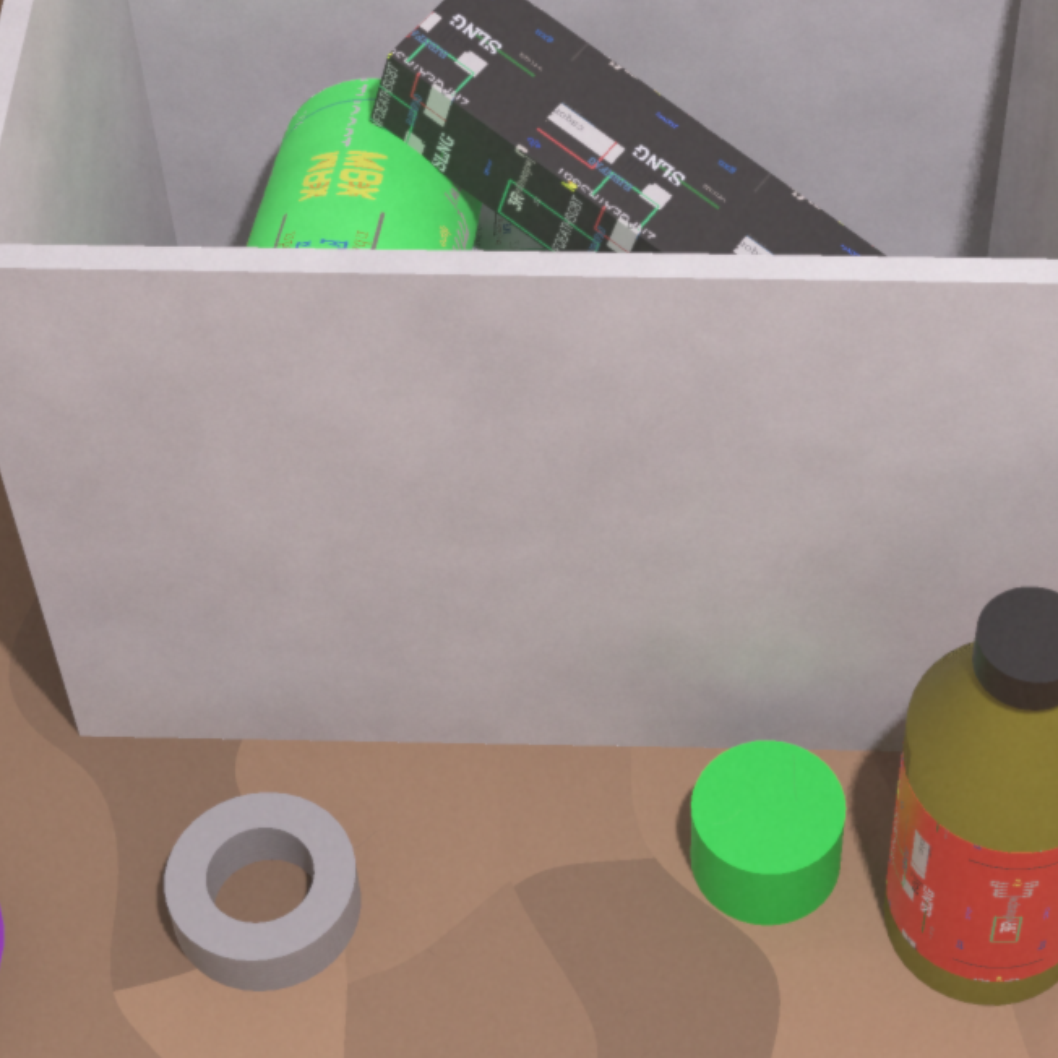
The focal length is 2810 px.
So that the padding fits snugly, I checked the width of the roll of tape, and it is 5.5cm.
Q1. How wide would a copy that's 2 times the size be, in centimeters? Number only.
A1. 11

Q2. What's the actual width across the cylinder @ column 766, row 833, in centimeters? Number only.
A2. 4.4

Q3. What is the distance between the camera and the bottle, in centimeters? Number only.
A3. 74

